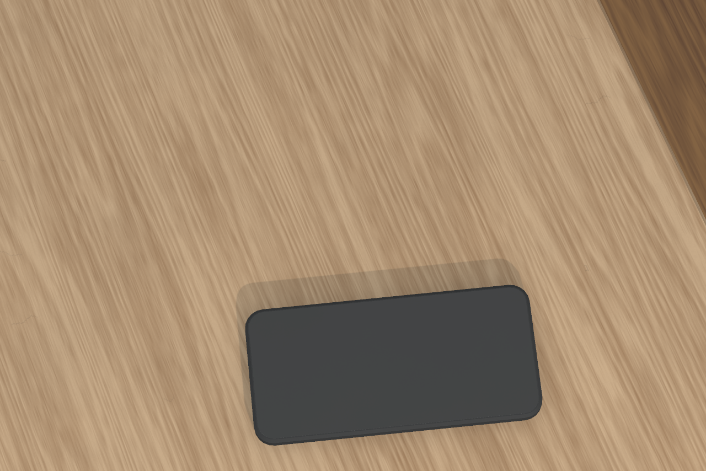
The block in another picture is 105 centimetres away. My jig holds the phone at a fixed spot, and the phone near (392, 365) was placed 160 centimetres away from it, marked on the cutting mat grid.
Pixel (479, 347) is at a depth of 160 centimetres.
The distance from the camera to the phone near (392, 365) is 160 centimetres.
